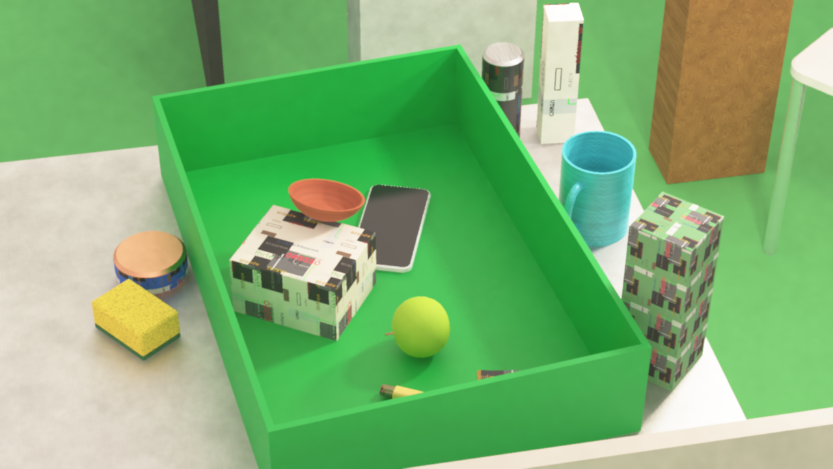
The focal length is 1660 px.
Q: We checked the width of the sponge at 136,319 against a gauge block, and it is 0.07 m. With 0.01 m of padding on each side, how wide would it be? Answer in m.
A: 0.09 m
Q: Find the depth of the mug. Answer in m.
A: about 2.09 m
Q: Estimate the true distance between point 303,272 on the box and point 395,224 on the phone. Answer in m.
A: about 0.23 m
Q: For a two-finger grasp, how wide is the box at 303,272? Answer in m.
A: about 0.18 m
